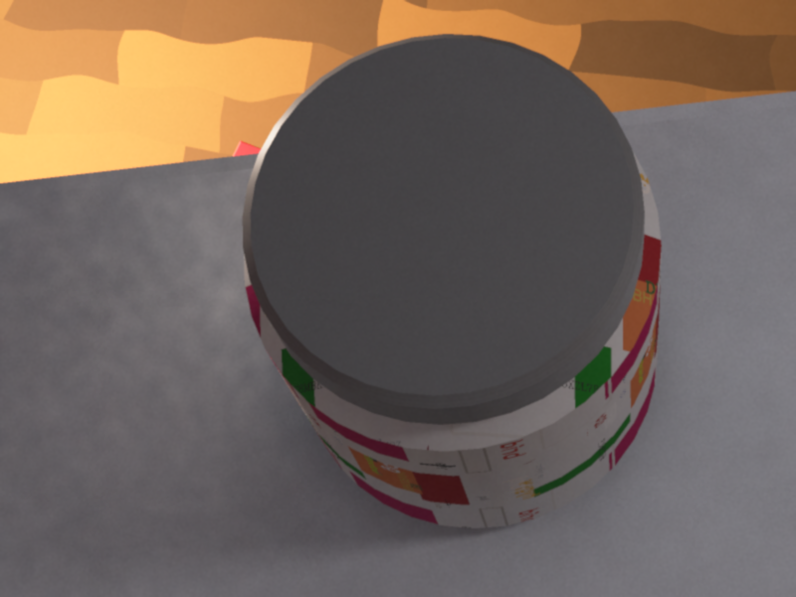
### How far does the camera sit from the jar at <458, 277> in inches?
13.6

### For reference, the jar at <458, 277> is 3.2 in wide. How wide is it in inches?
3.2

